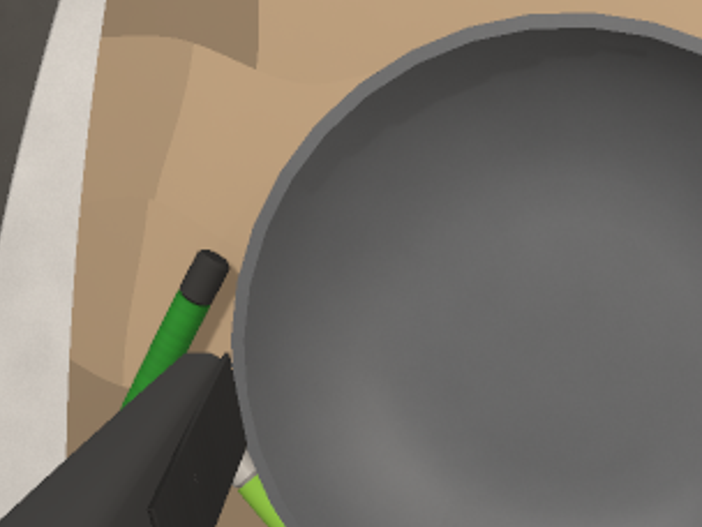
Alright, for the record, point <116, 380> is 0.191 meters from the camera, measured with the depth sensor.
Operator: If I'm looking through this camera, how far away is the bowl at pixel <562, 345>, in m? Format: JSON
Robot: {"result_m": 0.164}
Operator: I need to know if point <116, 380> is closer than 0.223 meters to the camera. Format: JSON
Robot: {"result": true}
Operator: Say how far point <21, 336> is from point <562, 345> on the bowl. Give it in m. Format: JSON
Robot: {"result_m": 0.11}
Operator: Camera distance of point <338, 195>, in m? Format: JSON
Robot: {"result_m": 0.161}
